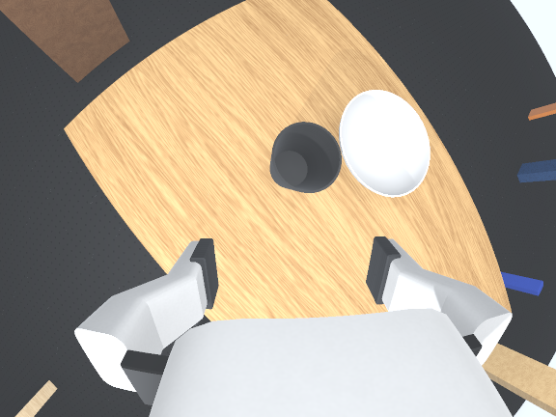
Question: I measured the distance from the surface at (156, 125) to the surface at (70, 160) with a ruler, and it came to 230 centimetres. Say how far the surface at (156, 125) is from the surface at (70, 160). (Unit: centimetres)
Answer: 230 centimetres

